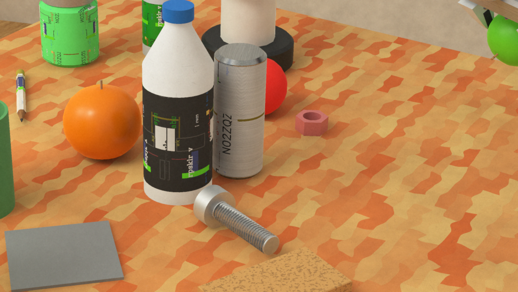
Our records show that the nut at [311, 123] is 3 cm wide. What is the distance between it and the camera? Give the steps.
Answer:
Physical size ≈ 3.0 cm, as given
Endpoints: (295, 122), (328, 123)
Size in the image = √((328 - 295)² + (123 - 122)²) = 33 px
Focal length ≈ 1140 px
Depth = focal length × physical size / size in the image = 1140 × 3.0 / 33 = 103.6 cm
